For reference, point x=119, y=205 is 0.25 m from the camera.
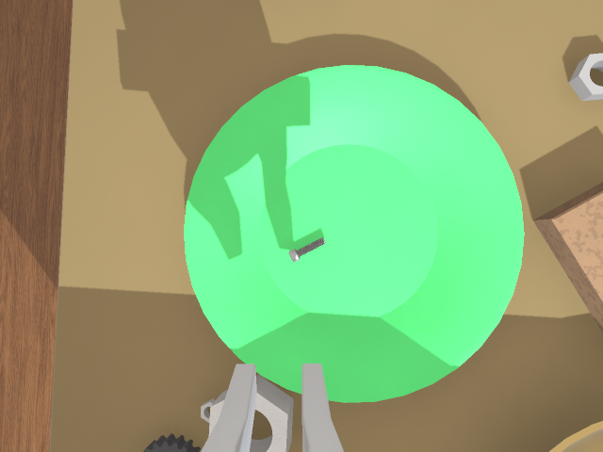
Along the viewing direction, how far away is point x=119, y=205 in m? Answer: 0.25 m
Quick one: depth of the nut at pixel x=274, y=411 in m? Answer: 0.216 m
